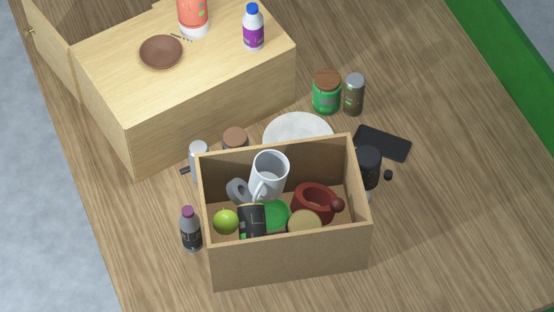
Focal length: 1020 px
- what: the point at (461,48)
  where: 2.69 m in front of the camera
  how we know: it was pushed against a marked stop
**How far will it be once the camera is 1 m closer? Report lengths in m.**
1.69

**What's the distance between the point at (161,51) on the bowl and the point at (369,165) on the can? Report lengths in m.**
0.55

